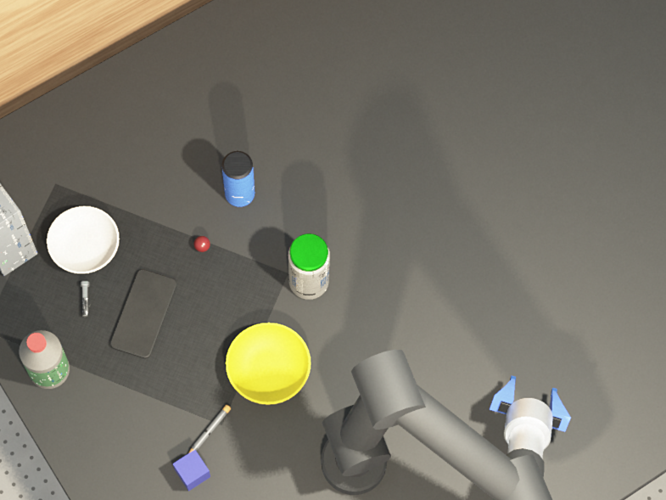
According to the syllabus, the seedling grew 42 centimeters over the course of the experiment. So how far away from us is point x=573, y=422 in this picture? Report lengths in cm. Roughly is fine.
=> 299 centimeters.
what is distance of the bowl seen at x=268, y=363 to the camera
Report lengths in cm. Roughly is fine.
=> 302 centimeters.
